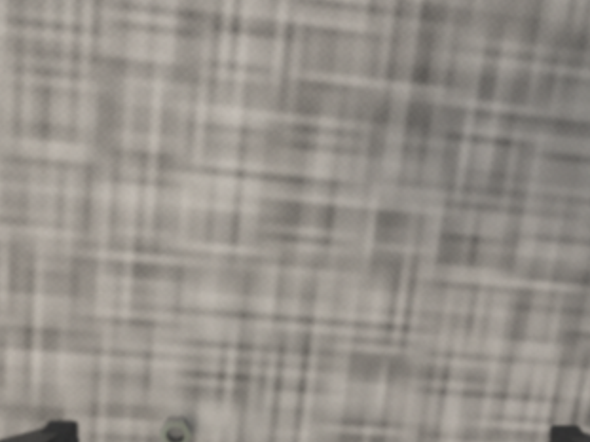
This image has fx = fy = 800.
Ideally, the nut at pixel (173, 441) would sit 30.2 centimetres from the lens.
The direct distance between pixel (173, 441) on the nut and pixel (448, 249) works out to 11.6 centimetres.
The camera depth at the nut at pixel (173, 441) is 27.7 centimetres.
